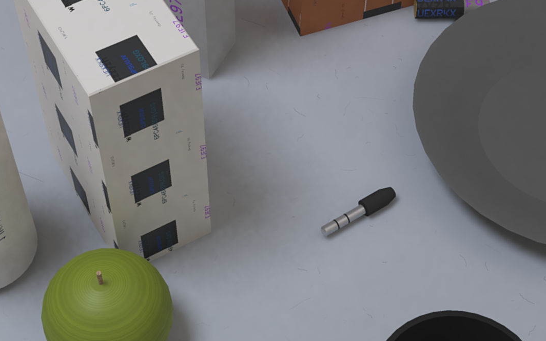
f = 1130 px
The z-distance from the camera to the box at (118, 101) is 54 centimeters.
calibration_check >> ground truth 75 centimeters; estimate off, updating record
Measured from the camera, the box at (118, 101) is 75 centimeters away.
